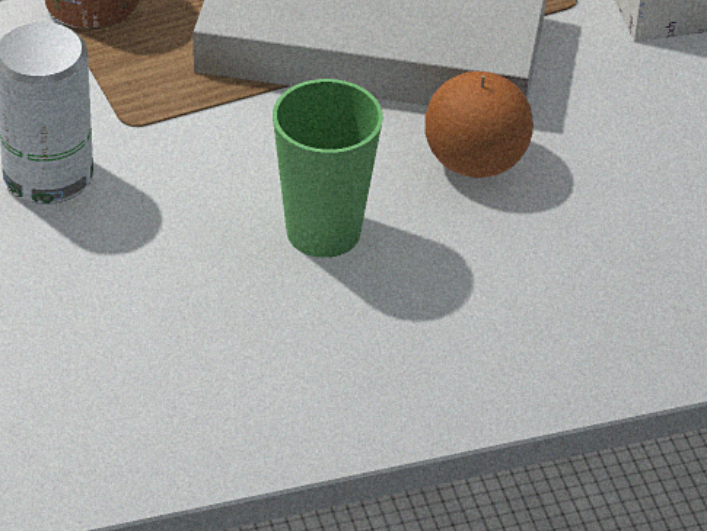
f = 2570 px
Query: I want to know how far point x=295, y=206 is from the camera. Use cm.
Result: 179 cm
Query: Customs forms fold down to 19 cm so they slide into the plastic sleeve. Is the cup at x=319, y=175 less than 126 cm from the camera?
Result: no
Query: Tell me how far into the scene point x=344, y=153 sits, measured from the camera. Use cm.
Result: 173 cm
